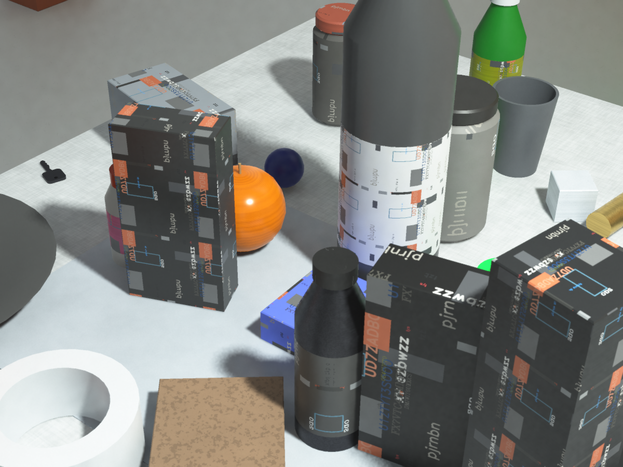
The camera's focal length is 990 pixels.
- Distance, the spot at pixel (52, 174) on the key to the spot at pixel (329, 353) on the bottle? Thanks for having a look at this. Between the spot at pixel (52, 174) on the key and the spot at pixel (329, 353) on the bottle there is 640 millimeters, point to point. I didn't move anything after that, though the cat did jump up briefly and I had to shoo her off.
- 640 millimeters.
